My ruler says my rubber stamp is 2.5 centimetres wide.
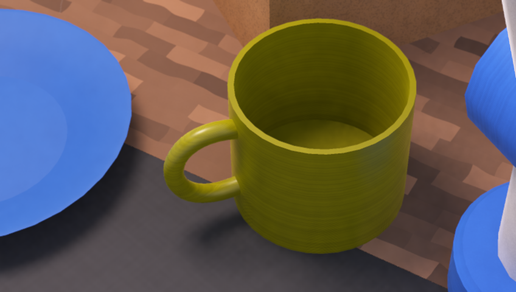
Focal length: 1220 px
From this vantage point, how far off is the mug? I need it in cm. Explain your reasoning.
True size ≈ 10.1 cm
Opposite edges: (228, 90), (406, 176)
Size in pixels = √((406 - 228)² + (176 - 90)²) = 198 px
Distance from the camera = focal length · true size / size in pixels = 1220 · 10.1 / 198 = 62.2 cm
